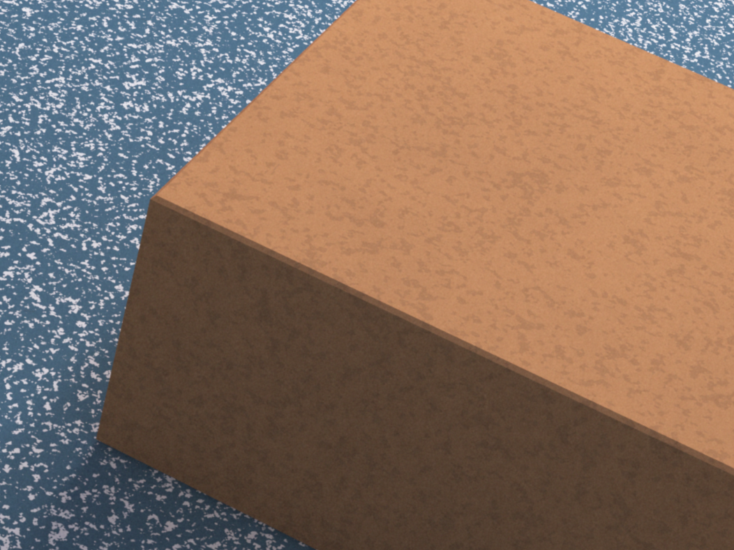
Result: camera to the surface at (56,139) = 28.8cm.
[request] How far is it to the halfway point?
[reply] 14.4cm
